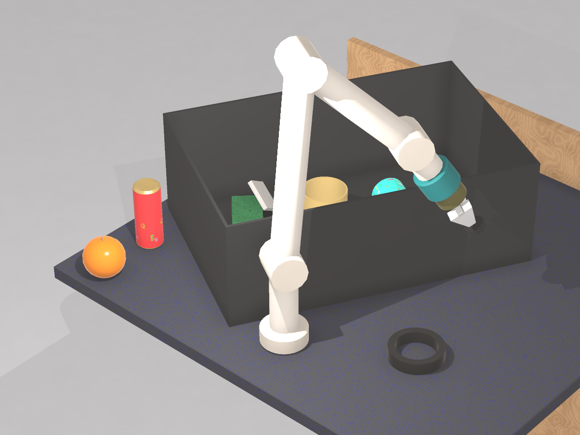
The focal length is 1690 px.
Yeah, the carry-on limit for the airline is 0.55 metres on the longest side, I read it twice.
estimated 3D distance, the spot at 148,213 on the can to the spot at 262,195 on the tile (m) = 0.24
